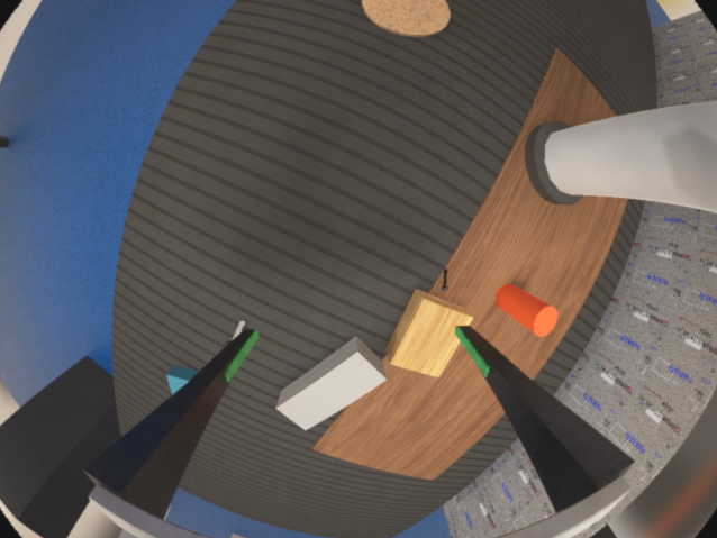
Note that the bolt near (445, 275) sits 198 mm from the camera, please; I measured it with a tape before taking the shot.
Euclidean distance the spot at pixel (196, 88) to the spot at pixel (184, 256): 144 mm
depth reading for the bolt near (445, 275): 198 mm
